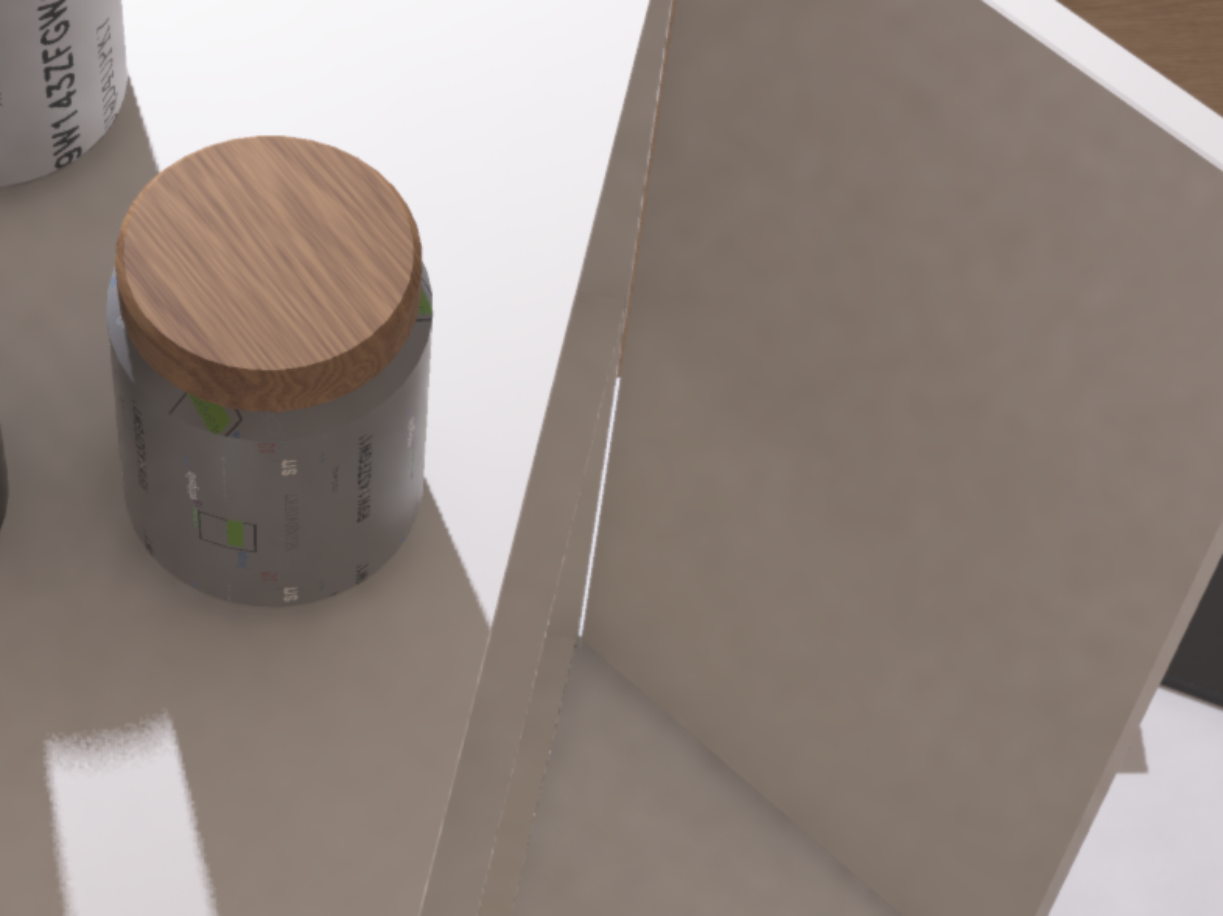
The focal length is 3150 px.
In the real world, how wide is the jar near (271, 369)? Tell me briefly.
It measures about 70 millimeters.

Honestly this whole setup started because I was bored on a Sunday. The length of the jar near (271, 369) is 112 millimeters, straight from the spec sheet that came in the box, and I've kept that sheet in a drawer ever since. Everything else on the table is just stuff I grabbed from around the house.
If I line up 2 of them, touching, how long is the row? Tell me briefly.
It works out to 224 millimeters.

